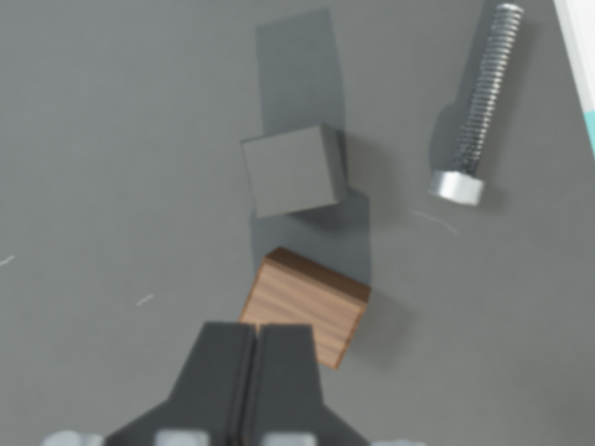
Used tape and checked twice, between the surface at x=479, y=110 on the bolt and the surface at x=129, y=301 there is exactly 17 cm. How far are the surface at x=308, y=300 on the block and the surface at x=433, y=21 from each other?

Straight line: 11.5 cm.

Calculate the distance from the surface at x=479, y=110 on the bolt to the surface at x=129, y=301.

It's 17 cm, as stated.

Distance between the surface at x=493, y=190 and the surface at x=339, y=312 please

7.6 cm

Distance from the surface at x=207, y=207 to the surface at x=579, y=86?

I get 15.2 cm.

